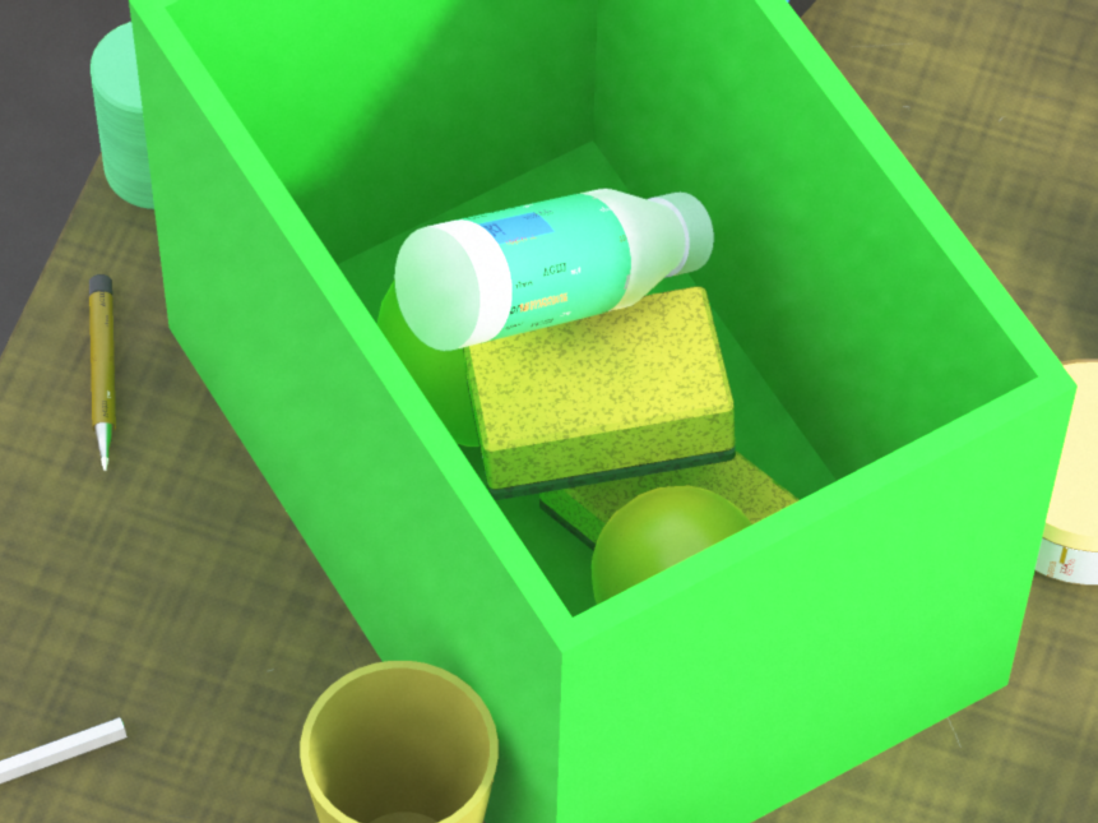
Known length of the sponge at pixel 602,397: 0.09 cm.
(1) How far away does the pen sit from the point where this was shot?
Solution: 1.67 m
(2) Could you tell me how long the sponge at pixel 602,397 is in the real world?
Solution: That 0.09 cm doesn't fit this picture. I'd estimate 0.09 m.
